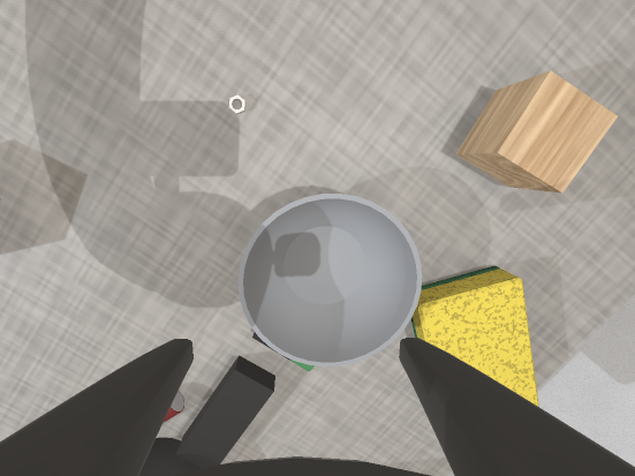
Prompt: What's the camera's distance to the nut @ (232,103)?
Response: About 20.2 cm.

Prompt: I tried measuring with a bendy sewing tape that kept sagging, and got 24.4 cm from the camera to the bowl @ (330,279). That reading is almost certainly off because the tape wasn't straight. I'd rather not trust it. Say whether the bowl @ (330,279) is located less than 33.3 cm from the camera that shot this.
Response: Yep.

